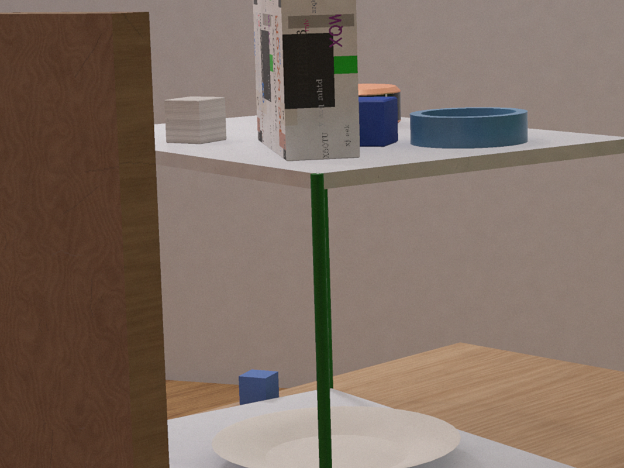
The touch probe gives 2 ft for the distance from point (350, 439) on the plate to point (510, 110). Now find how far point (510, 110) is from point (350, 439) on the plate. 2 ft
